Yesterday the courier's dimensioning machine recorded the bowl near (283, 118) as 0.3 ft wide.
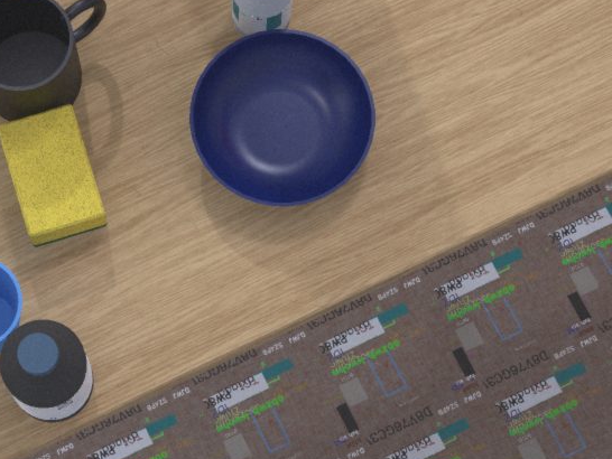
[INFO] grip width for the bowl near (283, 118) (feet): 0.3
